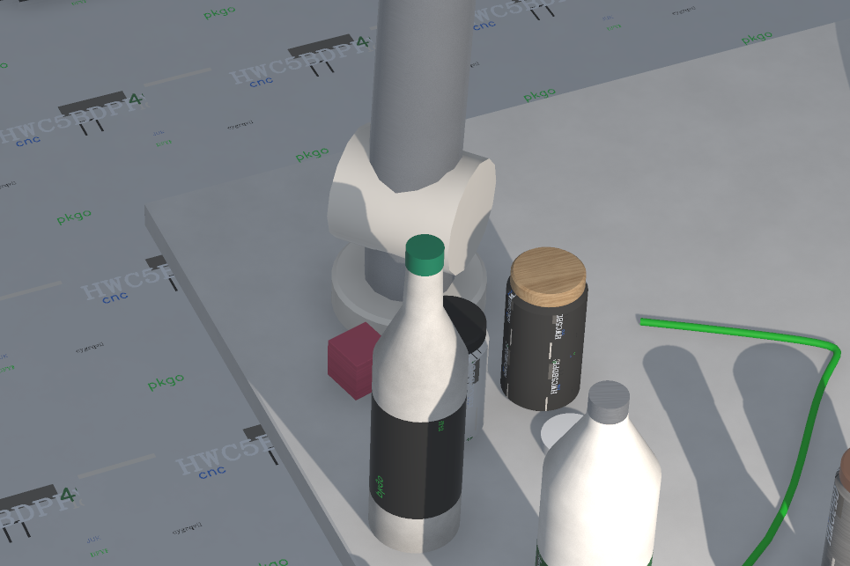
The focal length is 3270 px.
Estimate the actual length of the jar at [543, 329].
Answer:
0.15 meters
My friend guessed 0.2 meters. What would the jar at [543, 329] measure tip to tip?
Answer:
0.15 meters
